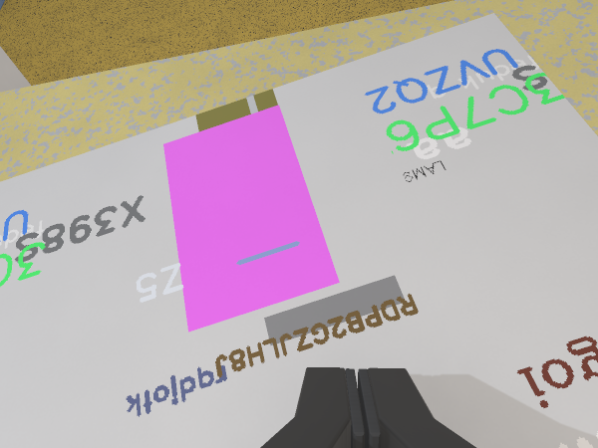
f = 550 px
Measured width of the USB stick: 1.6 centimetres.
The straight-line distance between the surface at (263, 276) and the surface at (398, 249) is 4 centimetres.
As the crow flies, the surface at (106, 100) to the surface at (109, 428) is 14 centimetres.
